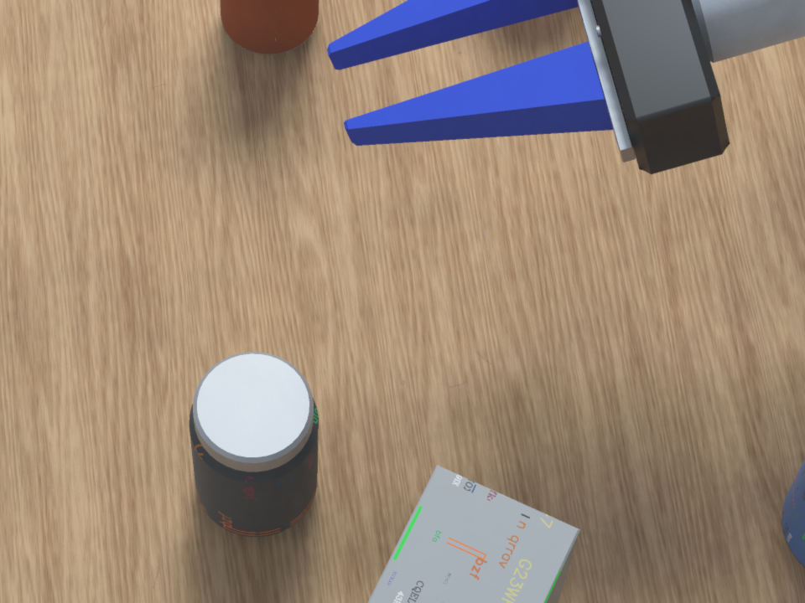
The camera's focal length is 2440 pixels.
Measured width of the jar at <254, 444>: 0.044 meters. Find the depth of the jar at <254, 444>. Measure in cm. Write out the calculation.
True size = 4.4 cm (given)
Endpoints: (191, 444), (317, 444)
Size in pixels = 317 - 191 = 126 px
Depth = focal length * true size / size in pixels = 2440 * 4.4 / 126 = 85.2 cm
